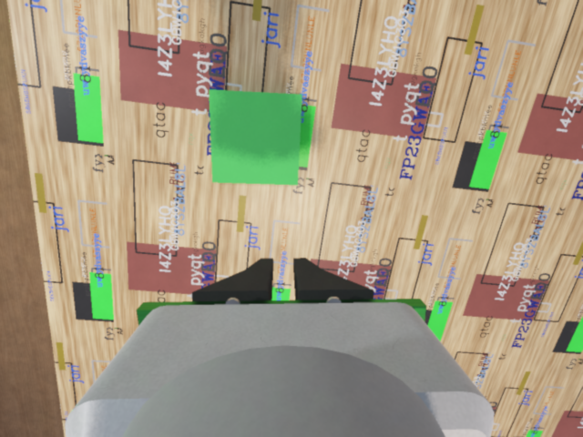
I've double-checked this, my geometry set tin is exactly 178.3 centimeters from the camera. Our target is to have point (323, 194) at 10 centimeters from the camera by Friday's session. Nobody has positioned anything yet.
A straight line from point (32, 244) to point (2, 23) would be 87.5 centimeters long.
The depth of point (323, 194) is 34.3 centimeters.
